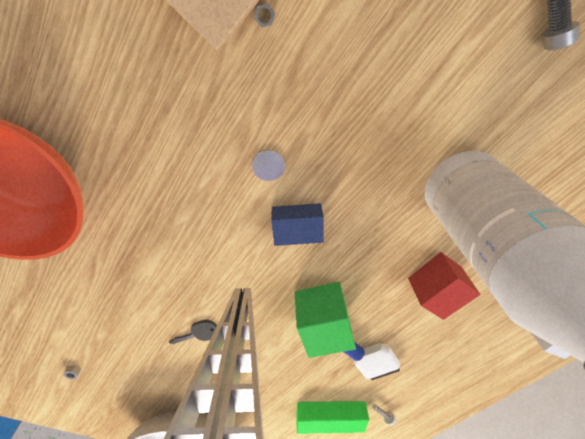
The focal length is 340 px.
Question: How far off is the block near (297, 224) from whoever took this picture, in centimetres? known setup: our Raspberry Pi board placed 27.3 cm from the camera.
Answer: about 22.9 cm

